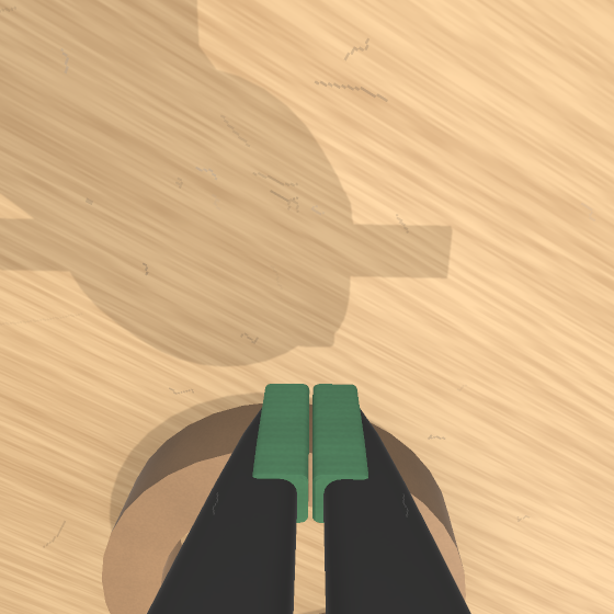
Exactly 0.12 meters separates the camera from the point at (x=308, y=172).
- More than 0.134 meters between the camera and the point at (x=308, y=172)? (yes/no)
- no
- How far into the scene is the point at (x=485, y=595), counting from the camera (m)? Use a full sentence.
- Along the camera's viewing axis, the point at (x=485, y=595) is 0.166 meters out.
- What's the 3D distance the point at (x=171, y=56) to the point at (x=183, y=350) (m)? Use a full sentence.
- The Euclidean distance from the point at (x=171, y=56) to the point at (x=183, y=350) measures 0.066 meters.
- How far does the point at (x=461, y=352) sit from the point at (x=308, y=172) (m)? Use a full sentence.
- A string stretched from the point at (x=308, y=172) to the point at (x=461, y=352) would measure 0.056 meters.
